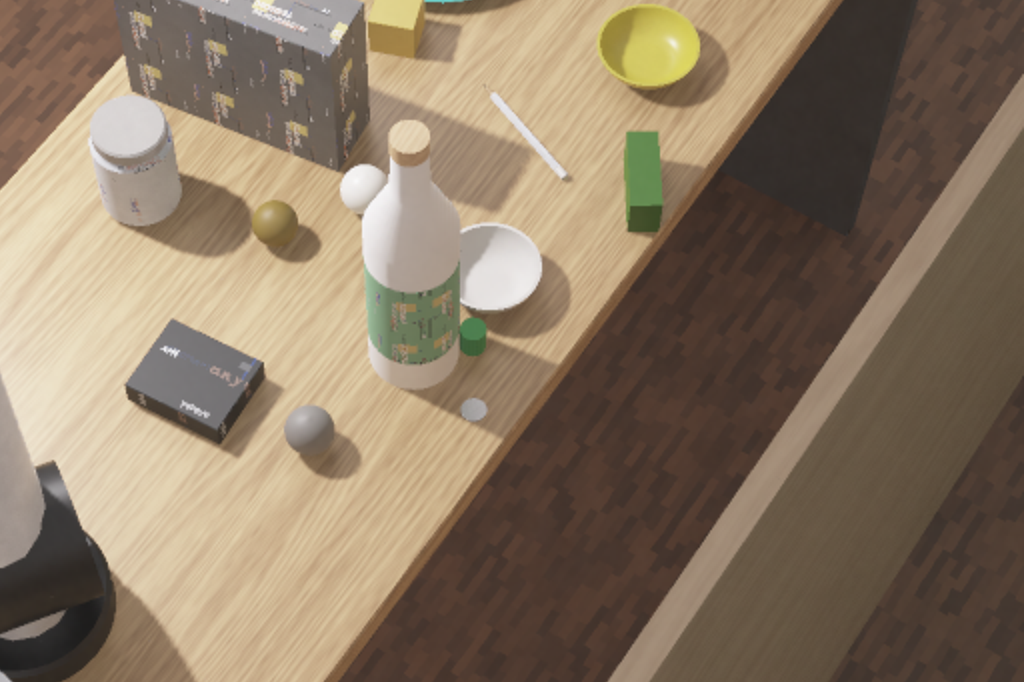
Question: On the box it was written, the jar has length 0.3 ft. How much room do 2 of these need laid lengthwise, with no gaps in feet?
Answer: 0.6 ft

